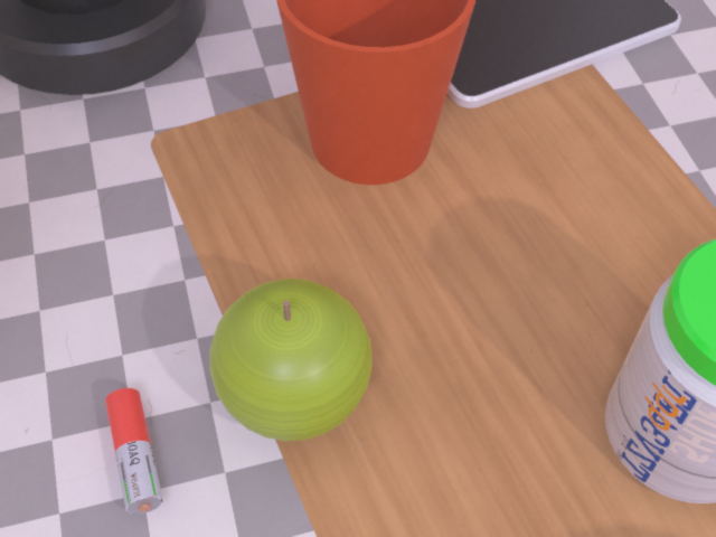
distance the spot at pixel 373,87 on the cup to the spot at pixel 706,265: 0.16m
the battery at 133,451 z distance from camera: 0.374m
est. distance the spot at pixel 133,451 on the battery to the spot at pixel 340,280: 0.124m
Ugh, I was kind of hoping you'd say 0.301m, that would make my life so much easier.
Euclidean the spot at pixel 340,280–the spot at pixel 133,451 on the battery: 0.124m
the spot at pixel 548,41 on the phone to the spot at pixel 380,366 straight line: 0.225m
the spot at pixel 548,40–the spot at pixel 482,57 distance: 0.04m
